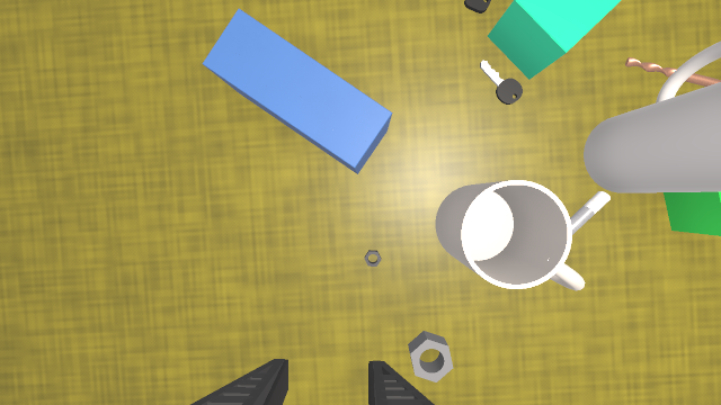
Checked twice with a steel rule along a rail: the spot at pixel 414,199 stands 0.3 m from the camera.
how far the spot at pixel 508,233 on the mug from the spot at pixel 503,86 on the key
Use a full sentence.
As the crow flies, the spot at pixel 508,233 on the mug to the spot at pixel 503,86 on the key is 0.137 m.
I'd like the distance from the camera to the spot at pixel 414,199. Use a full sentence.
The spot at pixel 414,199 is at a depth of 0.3 m.
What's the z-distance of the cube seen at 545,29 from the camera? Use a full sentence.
The cube seen at 545,29 has a depth from the camera of 0.239 m.
